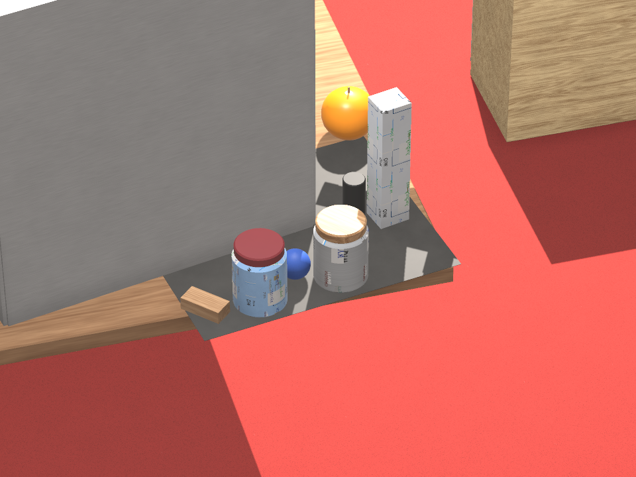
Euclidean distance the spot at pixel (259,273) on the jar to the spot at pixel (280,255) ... 0.04 m
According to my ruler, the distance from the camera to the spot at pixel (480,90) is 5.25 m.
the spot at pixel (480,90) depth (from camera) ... 5.25 m
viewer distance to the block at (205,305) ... 3.84 m
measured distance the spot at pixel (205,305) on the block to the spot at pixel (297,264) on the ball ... 0.14 m
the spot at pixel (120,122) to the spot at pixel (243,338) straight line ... 1.07 m
